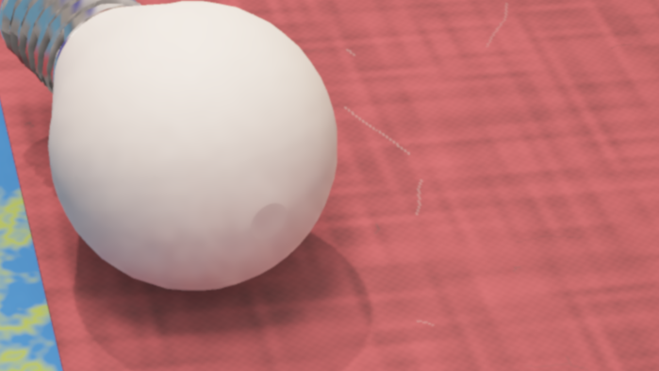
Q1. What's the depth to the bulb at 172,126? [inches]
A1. 17 inches.

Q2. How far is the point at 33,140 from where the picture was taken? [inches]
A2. 19.9 inches.

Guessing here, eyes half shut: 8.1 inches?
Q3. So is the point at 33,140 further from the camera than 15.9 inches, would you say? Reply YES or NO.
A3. YES.

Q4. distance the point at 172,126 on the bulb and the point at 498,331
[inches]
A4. 3.1 inches.

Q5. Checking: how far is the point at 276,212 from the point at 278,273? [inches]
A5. 1.4 inches.

